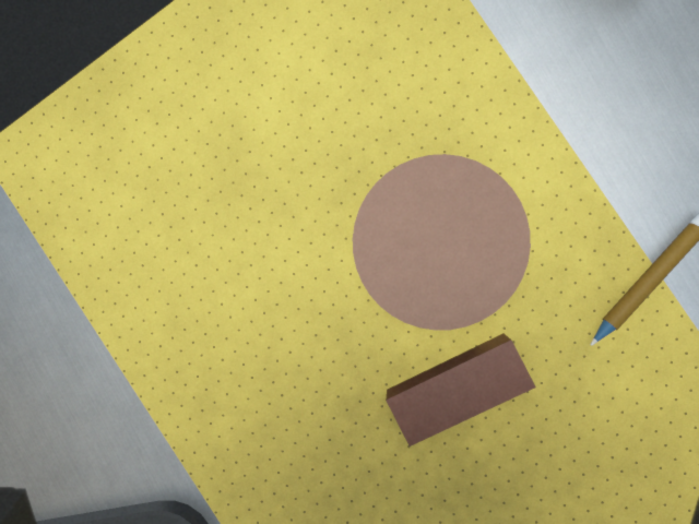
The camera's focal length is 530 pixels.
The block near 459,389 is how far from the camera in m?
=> 0.284
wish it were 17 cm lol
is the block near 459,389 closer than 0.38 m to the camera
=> yep
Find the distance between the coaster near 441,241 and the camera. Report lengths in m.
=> 0.301
